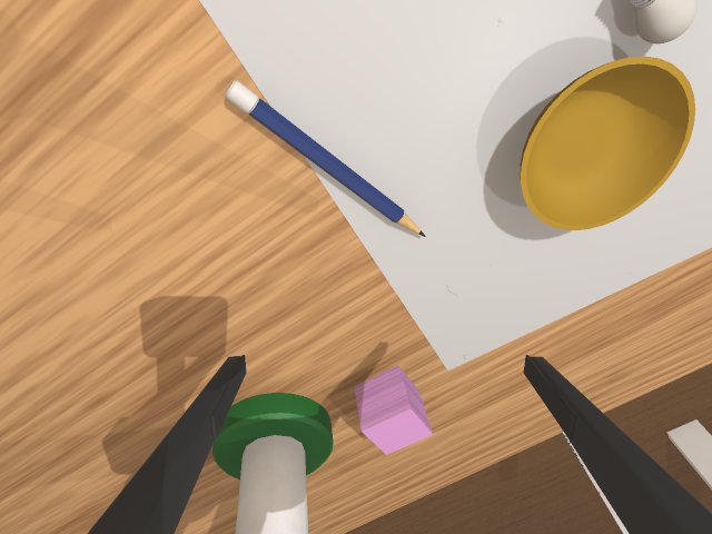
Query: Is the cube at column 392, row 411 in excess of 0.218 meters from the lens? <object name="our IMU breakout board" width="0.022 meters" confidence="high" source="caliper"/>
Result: yes
